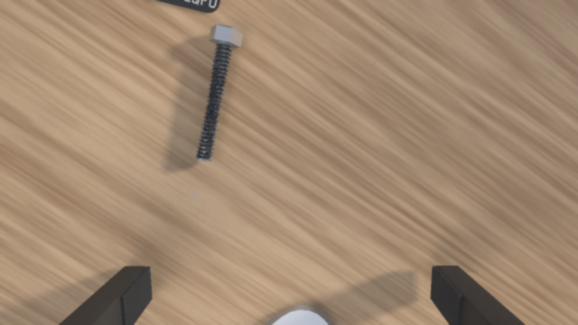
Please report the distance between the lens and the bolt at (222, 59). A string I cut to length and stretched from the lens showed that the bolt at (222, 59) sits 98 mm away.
98 mm
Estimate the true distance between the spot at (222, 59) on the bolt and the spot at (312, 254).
63 mm
